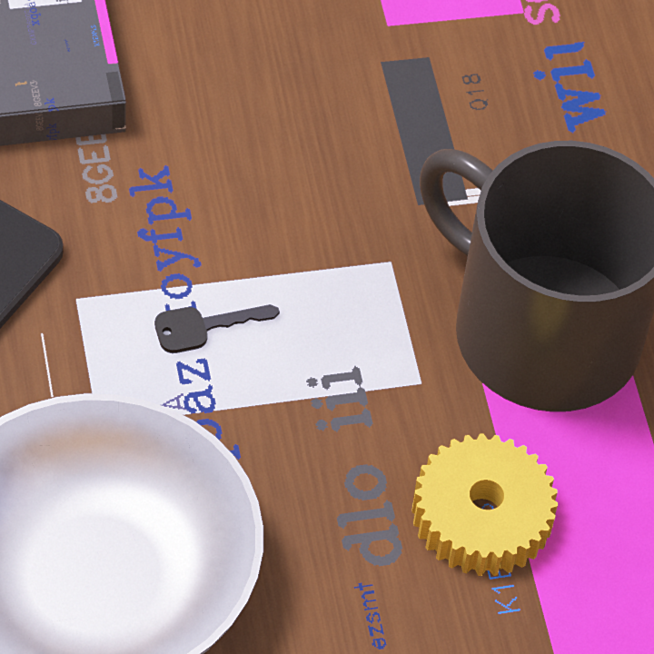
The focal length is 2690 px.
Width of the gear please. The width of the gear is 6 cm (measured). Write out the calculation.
Real size = 6.0 cm (from the question)
Answer: 6.0 cm
